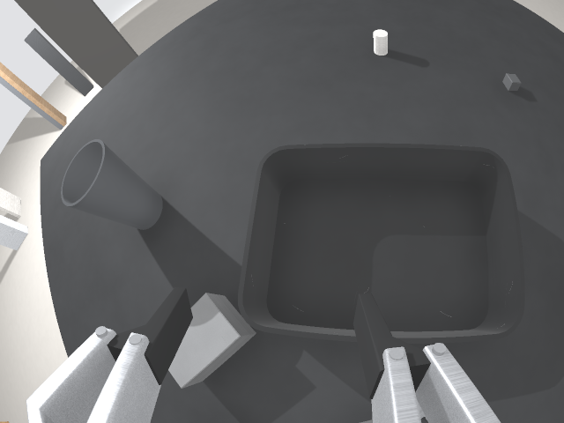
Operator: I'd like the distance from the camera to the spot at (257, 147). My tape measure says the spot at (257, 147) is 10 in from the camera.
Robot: 10 in
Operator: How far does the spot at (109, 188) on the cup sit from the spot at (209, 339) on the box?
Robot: approximately 5.4 in
